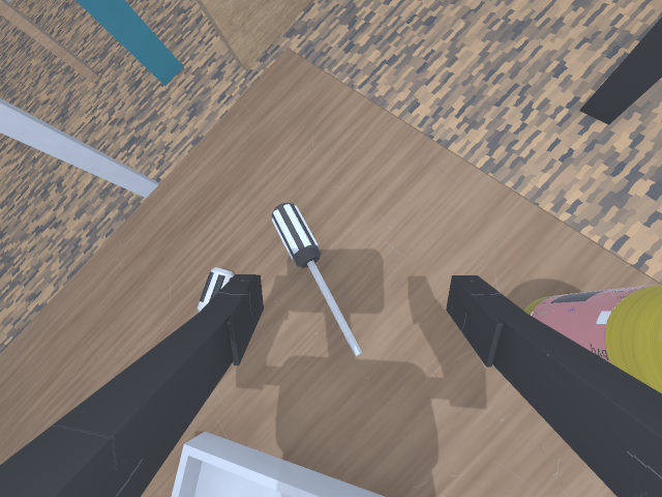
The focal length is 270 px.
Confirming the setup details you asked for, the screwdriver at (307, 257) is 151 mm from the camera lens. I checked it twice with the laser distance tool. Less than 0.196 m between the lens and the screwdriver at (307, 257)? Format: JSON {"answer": true}
